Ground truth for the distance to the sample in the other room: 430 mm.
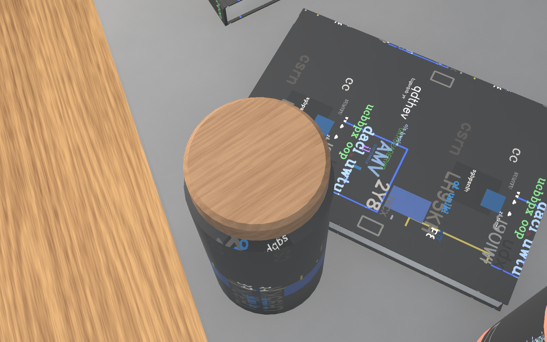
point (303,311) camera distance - 371 mm
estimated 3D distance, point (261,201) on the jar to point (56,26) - 1512 mm
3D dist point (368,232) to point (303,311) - 57 mm
